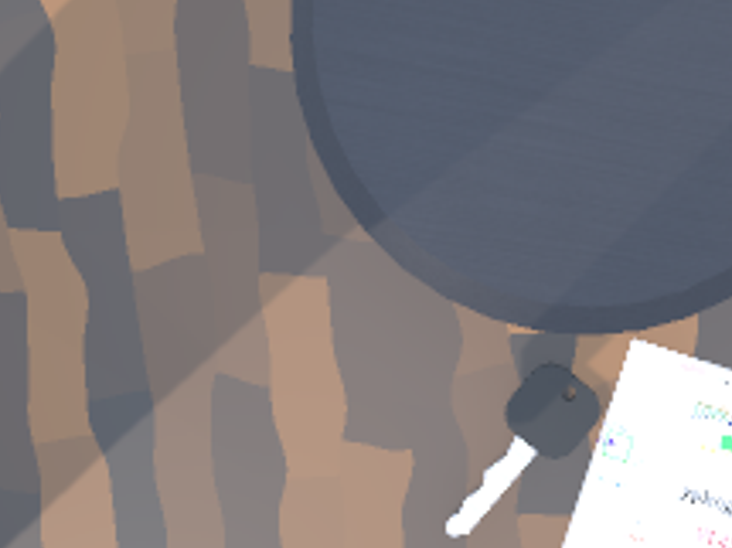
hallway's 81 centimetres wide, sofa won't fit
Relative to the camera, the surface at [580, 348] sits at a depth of 19.4 centimetres.
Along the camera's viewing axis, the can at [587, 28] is 8.7 centimetres out.
